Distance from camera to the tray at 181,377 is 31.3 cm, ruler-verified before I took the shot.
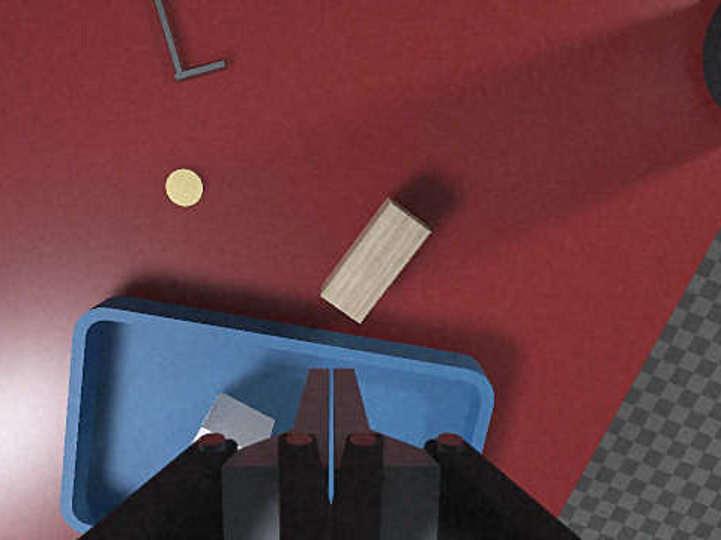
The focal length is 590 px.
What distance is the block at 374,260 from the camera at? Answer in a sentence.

The range from the camera to the block at 374,260 is 27.8 cm.

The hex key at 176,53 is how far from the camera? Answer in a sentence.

The camera is separated from the hex key at 176,53 by 27.5 cm.

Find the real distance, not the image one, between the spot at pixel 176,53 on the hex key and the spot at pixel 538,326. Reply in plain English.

Straight-line distance, the spot at pixel 176,53 on the hex key to the spot at pixel 538,326: 22.5 cm.

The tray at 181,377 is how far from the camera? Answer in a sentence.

The z-distance from the camera to the tray at 181,377 is 31.3 cm.

